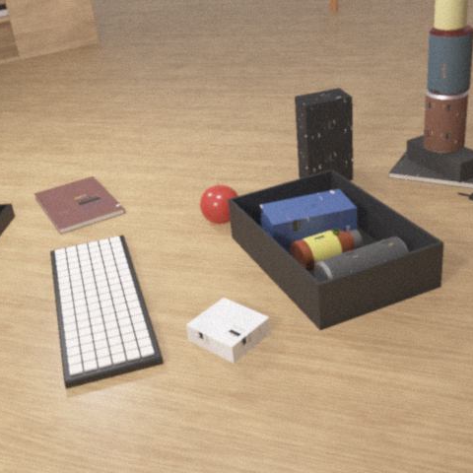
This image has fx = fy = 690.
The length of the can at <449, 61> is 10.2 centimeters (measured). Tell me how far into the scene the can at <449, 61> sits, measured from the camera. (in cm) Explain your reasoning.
Real span = 10.2 cm (given)
Edge pixels: (448, 95), (451, 31)
Span in pixels = sqrt((451 - 448)^2 + (95 - 31)^2) = 64 px
Distance from the camera = focal length * real span / span in pixels = 690 * 10.2 / 64 = 110.0 cm
